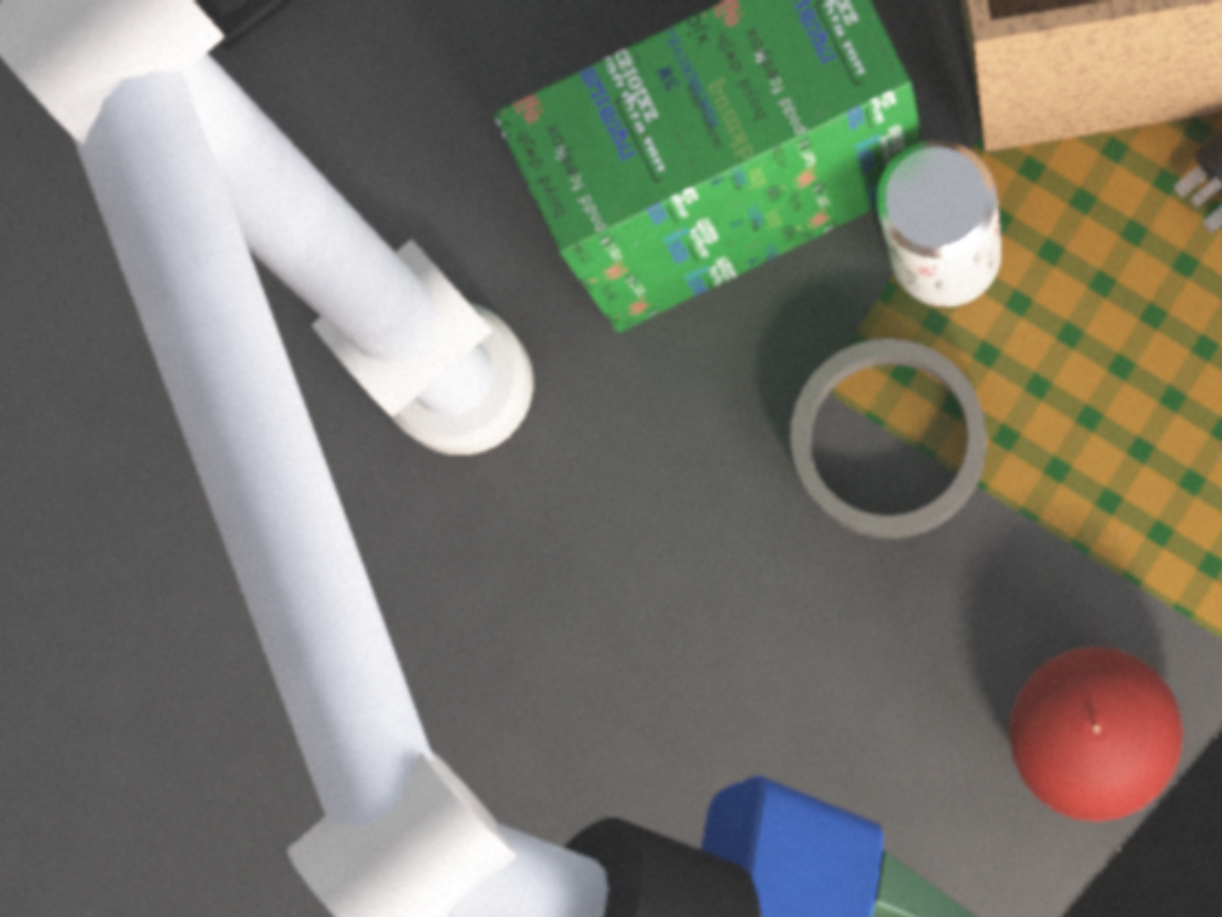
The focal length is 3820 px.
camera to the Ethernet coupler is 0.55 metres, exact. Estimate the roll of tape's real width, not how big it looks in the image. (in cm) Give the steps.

Depth ≈ 180.3 cm
Opposite edges: (820, 368), (959, 508)
Size in pixels = √((959 - 820)² + (508 - 368)²) = 197 px
Actual size = depth × size in pixels / focal length = 180.3 × 197 / 3820 = 9.3 cm
